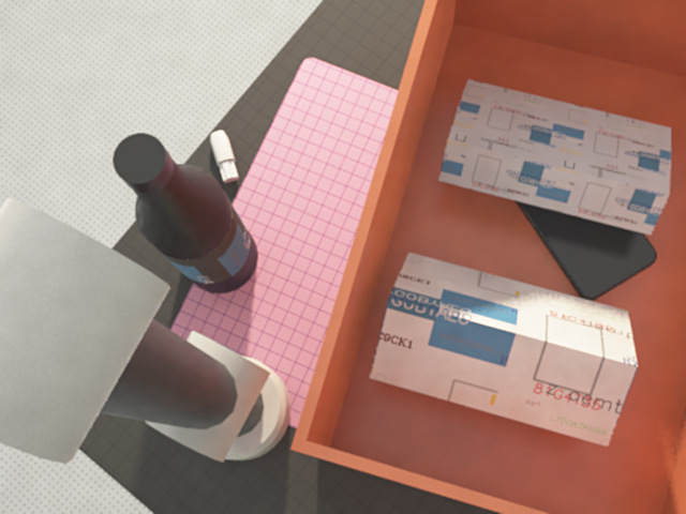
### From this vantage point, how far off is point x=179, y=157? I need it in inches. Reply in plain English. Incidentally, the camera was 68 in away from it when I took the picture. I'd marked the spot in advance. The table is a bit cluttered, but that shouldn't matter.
The camera depth at point x=179, y=157 is 68 in.

